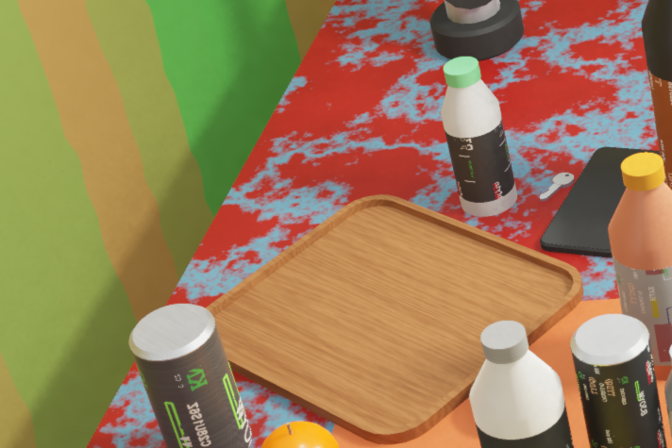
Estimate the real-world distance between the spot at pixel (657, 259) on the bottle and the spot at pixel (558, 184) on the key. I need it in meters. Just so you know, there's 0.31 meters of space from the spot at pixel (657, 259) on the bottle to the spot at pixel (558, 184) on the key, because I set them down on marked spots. 0.31 meters.
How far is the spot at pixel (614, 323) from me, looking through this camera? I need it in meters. Approximately 1.25 meters.
